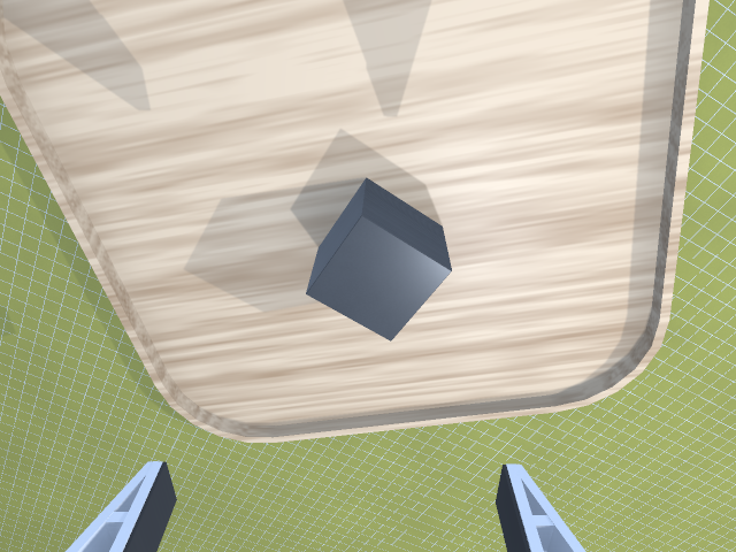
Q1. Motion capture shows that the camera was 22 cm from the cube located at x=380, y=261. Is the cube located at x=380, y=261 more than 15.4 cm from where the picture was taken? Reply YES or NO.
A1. YES

